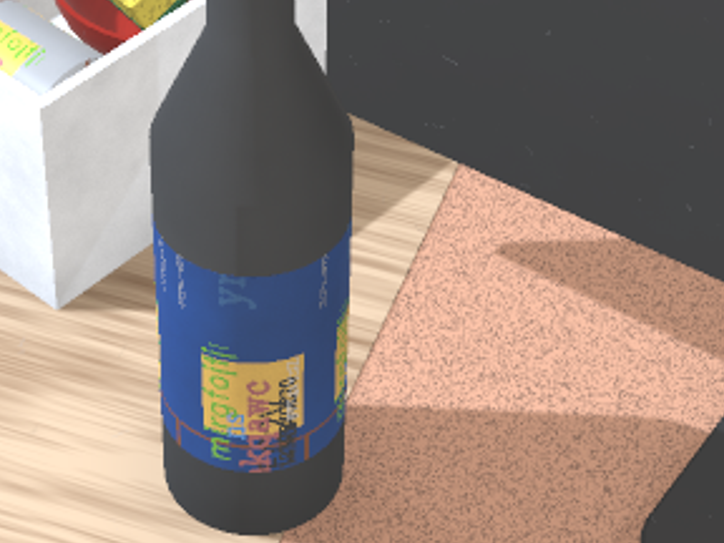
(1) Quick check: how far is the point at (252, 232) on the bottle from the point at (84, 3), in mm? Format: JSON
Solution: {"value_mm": 371}
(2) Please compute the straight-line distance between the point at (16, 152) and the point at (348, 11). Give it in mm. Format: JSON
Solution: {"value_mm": 156}
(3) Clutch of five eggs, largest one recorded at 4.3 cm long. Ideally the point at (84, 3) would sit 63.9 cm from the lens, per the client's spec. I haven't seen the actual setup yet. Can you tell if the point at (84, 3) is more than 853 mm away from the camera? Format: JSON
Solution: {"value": true}
